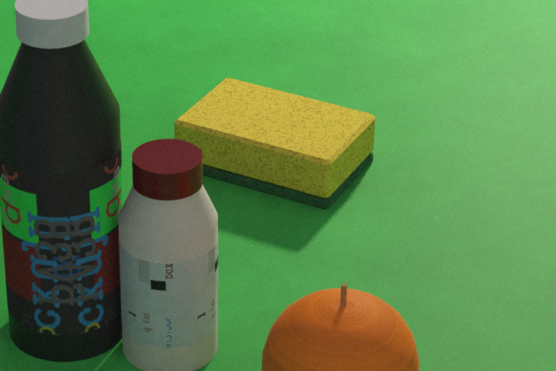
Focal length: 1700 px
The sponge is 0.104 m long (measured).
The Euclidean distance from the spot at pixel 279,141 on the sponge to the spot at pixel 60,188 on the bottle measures 0.189 m.
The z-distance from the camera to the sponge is 0.877 m.
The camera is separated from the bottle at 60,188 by 0.714 m.
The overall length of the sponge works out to 0.104 m.
